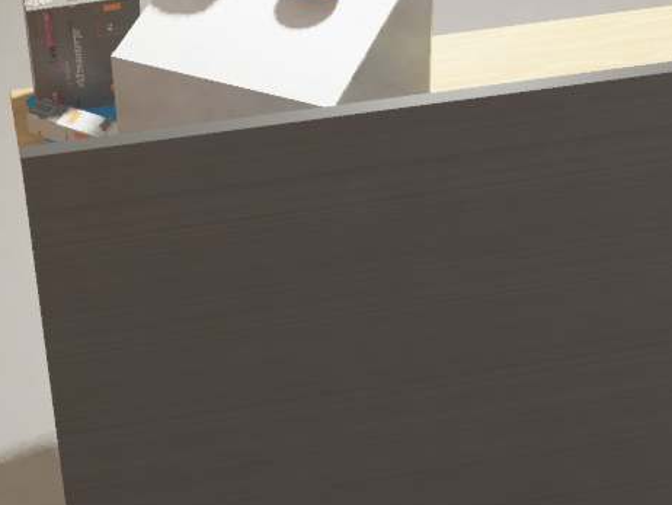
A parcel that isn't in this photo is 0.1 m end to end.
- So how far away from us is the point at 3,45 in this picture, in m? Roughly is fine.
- 4.8 m
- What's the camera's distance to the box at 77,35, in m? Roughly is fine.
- 3.4 m
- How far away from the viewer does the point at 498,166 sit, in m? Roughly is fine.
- 2.8 m
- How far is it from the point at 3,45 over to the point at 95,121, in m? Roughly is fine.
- 1.4 m
